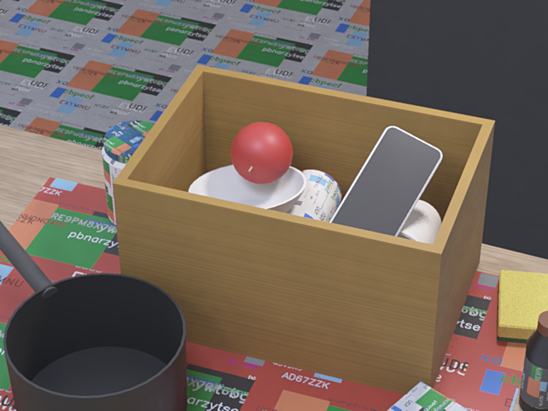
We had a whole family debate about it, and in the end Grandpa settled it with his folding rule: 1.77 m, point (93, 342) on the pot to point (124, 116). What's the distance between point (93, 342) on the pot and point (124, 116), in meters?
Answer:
1.77
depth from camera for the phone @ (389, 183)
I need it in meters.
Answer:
1.44
